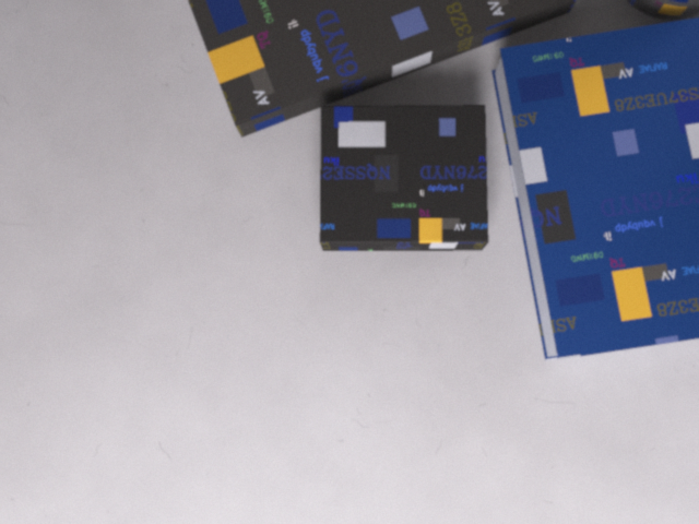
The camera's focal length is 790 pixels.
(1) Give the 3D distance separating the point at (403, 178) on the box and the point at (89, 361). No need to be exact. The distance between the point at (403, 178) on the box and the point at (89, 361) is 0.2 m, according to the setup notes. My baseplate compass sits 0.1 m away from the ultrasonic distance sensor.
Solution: 0.2 m, as you mentioned.
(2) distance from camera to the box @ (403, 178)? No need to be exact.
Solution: 0.42 m from the camera.
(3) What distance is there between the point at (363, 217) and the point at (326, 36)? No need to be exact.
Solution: Straight line: 0.11 m.
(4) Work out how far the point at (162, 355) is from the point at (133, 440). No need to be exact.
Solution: I get 0.05 m.
